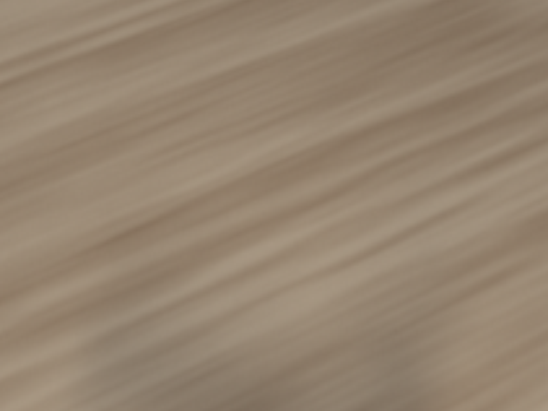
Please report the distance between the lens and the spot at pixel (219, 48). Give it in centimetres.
34.3 cm.

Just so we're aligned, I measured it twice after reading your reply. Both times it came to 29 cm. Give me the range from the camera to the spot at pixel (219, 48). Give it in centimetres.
29 cm.

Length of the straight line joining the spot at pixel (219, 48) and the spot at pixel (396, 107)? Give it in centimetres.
5.7 cm.

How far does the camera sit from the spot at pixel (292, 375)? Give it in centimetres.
22.3 cm.

